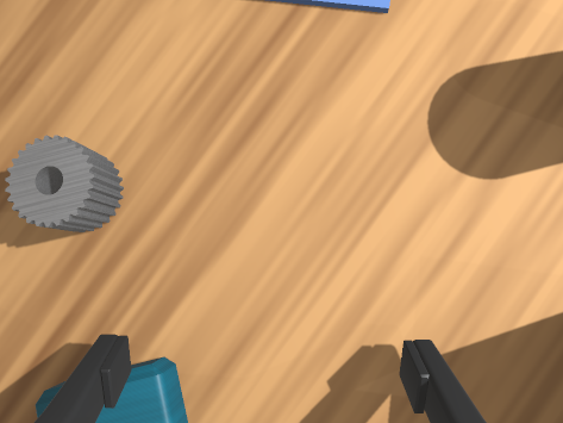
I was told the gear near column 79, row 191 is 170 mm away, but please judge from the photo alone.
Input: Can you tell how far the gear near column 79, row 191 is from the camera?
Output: 123 mm.
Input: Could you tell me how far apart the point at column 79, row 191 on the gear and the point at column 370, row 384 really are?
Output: 99 mm.
